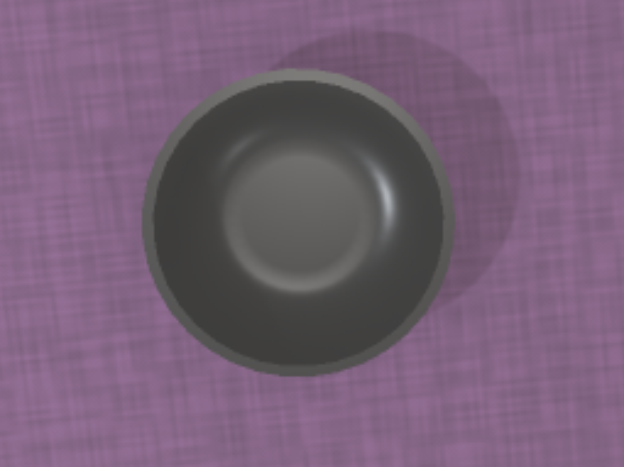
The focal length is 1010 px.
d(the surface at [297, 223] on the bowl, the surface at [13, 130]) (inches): 3.3
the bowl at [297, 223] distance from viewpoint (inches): 11.2
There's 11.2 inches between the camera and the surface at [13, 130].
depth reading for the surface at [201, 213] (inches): 11.1
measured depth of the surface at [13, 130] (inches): 11.2
